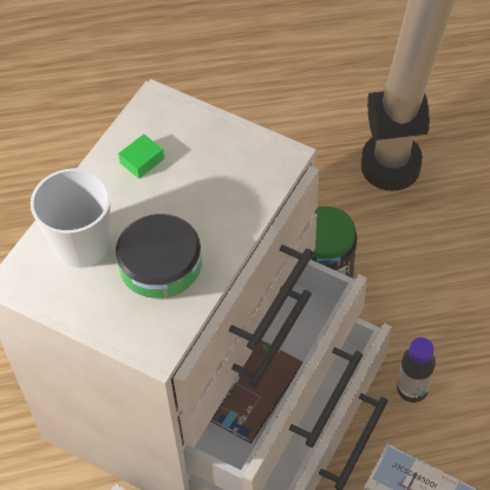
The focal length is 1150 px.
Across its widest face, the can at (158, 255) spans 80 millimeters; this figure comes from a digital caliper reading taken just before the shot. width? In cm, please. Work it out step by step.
Real span ≈ 8.0 cm, as given
Answer: 8.0 cm
